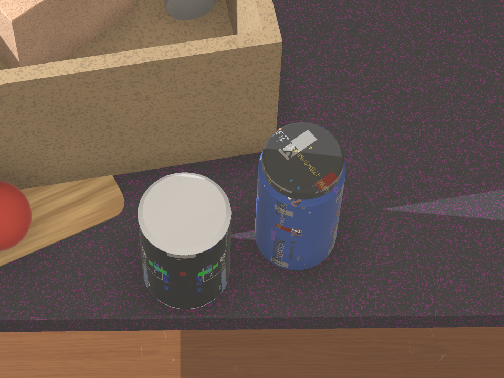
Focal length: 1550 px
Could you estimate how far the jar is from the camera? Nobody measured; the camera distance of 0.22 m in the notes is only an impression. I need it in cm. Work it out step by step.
Physical size ≈ 6.8 cm
Edge pixels: (257, 191), (341, 200)
Size in pixels = √((341 - 257)² + (200 - 191)²) = 84 px
Depth = focal length · physical size / size in pixels = 1550 · 6.8 / 84 = 125.5 cm
